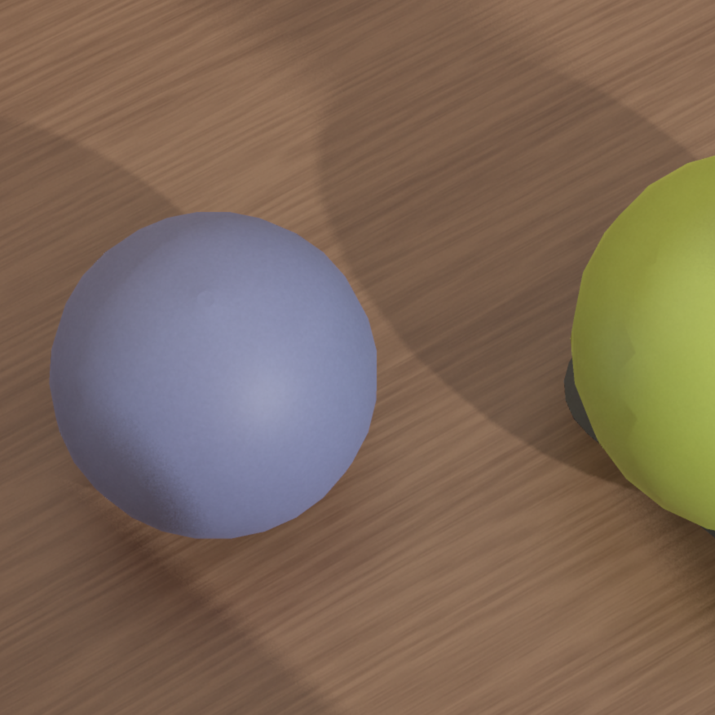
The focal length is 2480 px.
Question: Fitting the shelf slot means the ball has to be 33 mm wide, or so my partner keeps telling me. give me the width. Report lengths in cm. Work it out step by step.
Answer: Distance from the camera ~ 43.2 cm
Edge pixels: (50, 375), (376, 375)
Size in pixels = 376 - 50 = 326 px
Physical size = distance from the camera * size in pixels / focal length = 43.2 * 326 / 2480 = 5.7 cm
